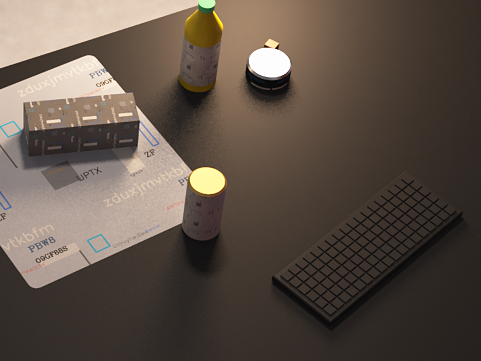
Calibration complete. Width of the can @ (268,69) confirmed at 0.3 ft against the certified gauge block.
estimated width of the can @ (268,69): 0.3 ft
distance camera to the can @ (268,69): 10.6 ft
